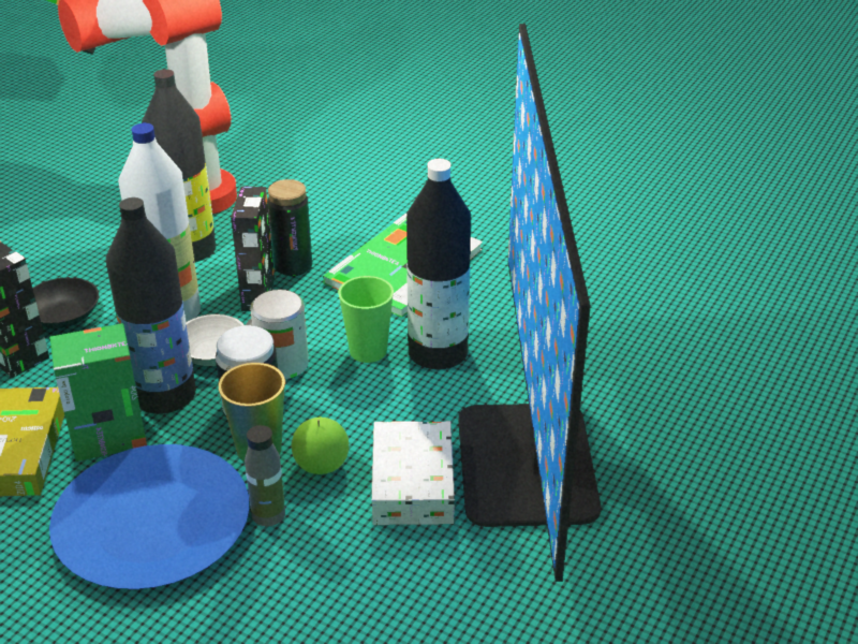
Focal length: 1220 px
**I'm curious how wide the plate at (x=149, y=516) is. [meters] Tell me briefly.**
Width-wise, the plate at (x=149, y=516) comes in at 0.24 metres.

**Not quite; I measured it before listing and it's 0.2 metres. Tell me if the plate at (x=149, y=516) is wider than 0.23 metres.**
no

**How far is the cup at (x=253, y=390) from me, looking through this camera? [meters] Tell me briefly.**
The distance from the camera to the cup at (x=253, y=390) is 1.33 metres.

